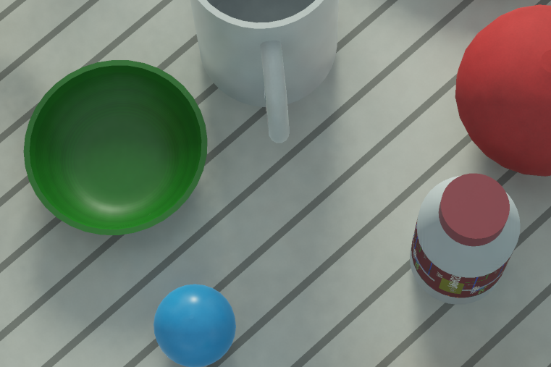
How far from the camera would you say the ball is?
About 709 mm.

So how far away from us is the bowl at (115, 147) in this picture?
About 783 mm.

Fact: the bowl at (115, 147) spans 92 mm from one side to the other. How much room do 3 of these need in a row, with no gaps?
276 mm.

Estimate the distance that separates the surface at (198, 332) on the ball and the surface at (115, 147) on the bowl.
About 118 mm.

